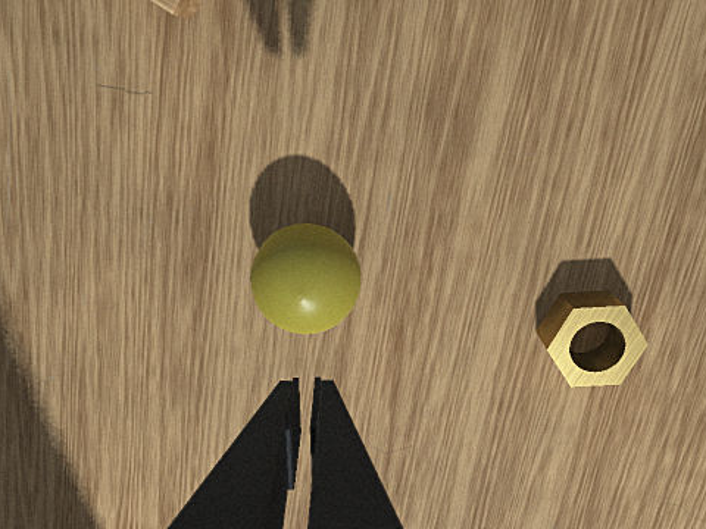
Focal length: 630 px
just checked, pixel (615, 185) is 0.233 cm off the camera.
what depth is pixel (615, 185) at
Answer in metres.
It looks closer to 0.233 meters, so I'd double-check that 0.233 cm.
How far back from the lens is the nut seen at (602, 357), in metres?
0.244 meters from the camera.
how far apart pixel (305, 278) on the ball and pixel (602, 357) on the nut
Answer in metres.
About 0.123 meters.
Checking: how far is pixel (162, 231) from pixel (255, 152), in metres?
The distance is about 0.048 meters.
